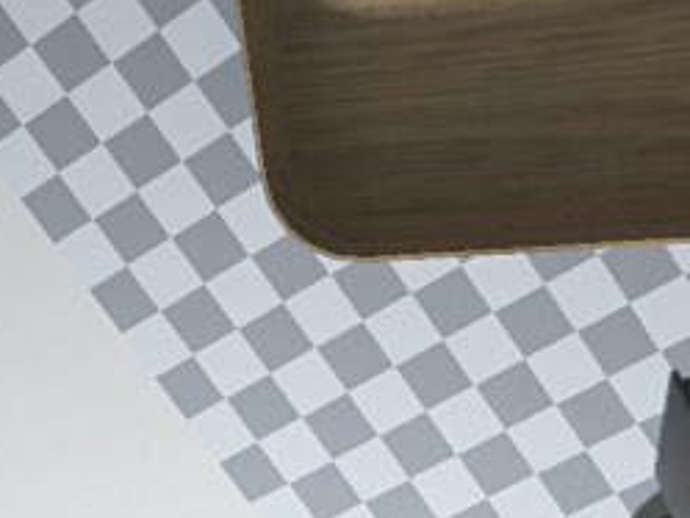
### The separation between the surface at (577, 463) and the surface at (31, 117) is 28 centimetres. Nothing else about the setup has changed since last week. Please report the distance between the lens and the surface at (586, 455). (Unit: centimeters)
49.8

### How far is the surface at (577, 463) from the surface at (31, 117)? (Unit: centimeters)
28

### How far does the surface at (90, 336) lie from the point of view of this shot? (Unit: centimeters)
51.2

